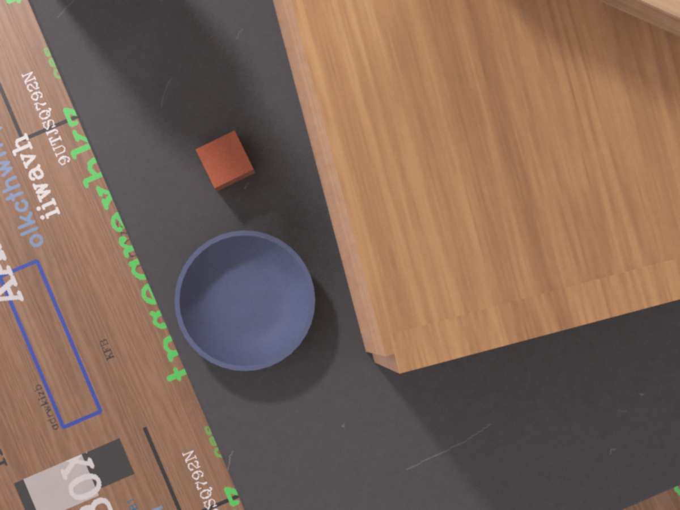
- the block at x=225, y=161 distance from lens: 1304 mm
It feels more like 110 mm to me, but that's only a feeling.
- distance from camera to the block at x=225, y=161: 1304 mm
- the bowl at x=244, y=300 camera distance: 1323 mm
